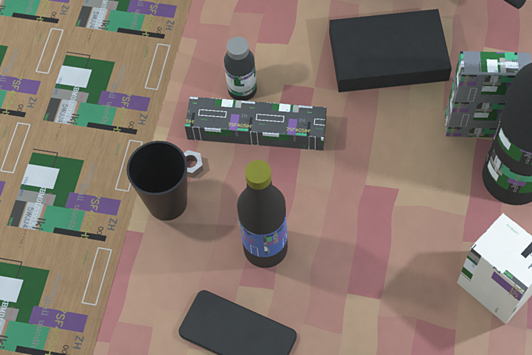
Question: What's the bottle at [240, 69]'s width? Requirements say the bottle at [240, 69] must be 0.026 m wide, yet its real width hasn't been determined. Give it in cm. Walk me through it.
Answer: Depth ≈ 138.4 cm
Endpoints: (225, 70), (254, 67)
Size in the image = √((254 − 225)² + (70 − 67)²) = 29 px
Focal length ≈ 990 px
Real size = depth × size in the image / focal length = 138.4 × 29 / 990 = 4.1 cm
